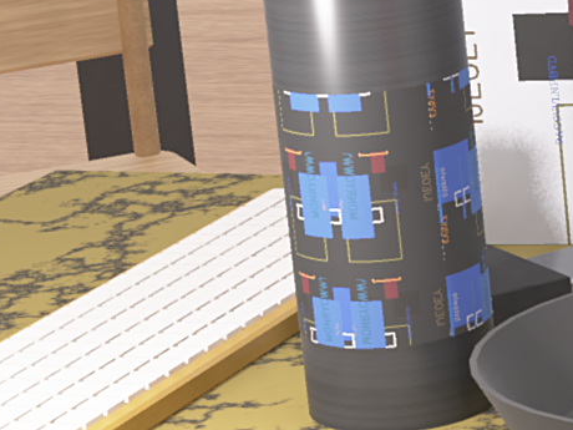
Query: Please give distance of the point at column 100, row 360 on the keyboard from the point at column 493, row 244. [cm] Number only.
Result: 28
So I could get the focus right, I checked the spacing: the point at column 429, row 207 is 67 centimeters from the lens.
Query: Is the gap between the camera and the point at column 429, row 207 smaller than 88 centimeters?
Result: yep
